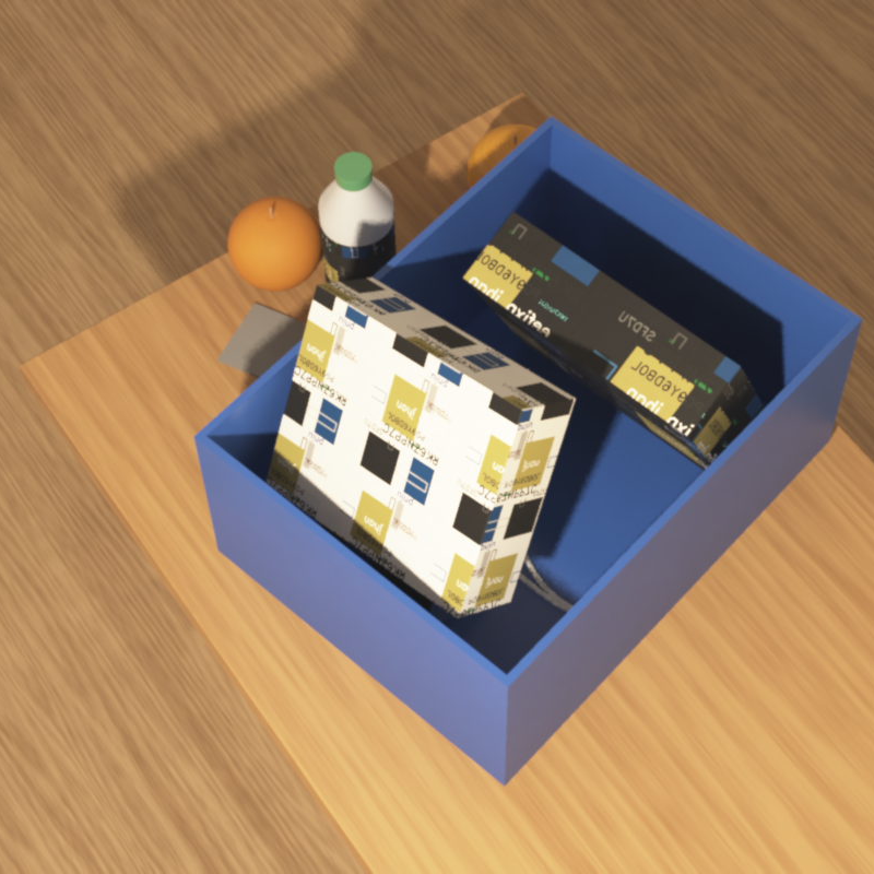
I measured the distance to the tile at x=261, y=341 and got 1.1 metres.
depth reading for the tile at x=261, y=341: 1.1 metres.
